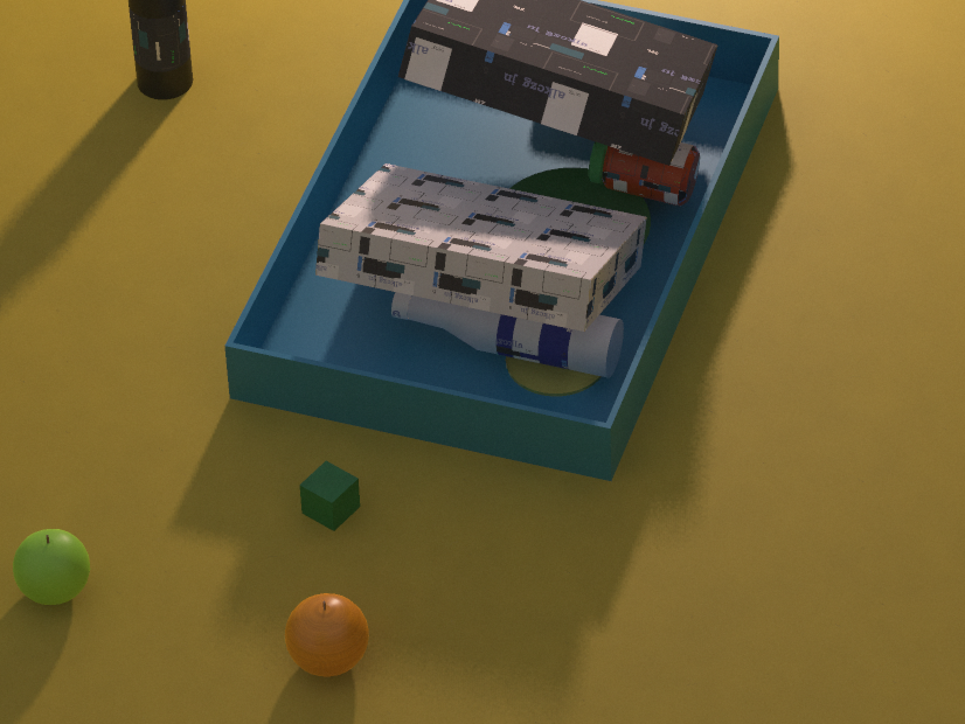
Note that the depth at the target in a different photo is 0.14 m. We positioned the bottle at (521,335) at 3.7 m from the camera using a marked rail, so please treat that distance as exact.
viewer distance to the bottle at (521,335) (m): 3.7
